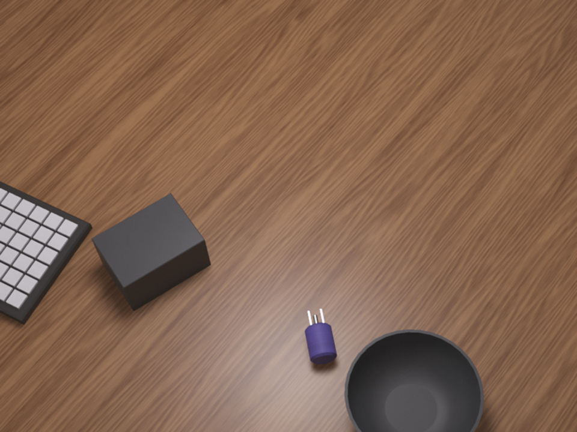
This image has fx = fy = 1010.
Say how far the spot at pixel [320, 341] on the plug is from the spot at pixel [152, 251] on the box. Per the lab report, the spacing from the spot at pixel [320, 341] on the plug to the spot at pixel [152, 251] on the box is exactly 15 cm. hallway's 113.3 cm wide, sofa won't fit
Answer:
15 cm
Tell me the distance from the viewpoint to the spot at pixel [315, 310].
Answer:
81.4 cm
